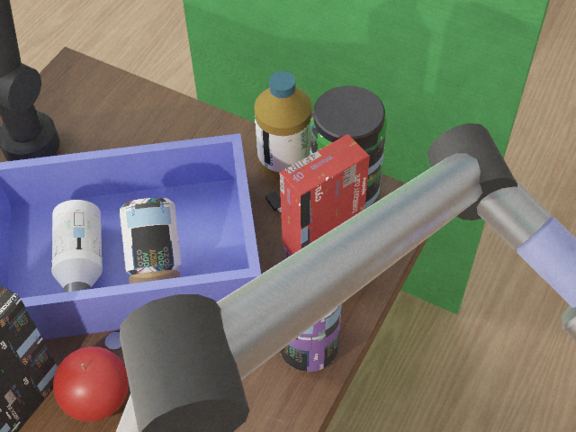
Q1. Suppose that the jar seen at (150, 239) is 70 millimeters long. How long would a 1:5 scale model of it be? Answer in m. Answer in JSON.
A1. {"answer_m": 0.014}

